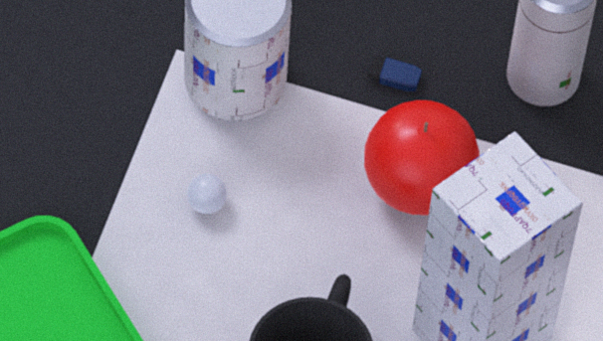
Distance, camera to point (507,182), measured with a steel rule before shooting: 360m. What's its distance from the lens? That 360m doesn't fit this picture. I'd estimate 2.19m.
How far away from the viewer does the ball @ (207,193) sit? 2.37m.
